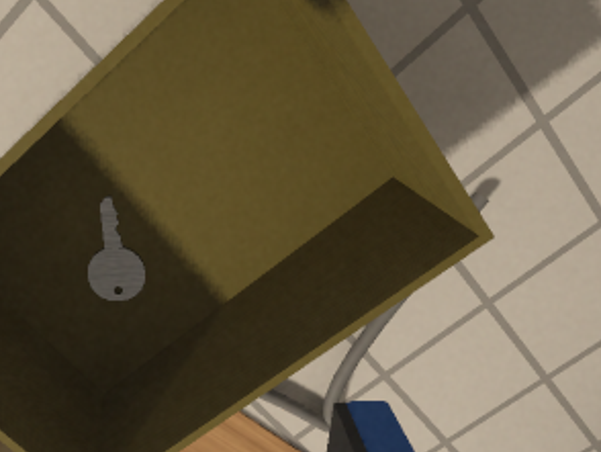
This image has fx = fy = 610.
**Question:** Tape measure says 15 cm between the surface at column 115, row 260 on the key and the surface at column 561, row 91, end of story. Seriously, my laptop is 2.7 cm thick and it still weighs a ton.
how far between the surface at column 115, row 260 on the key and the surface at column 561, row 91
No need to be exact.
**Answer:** 15 cm

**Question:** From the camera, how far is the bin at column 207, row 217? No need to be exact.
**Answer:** 20 cm

